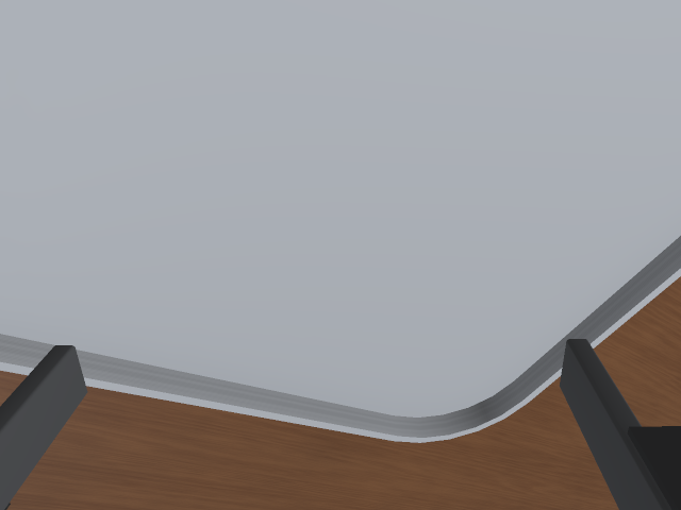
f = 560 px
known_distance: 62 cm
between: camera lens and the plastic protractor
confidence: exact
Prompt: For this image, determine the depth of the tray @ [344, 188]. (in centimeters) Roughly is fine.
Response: 16 cm

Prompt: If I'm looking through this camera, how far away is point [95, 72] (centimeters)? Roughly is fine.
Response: 13 cm

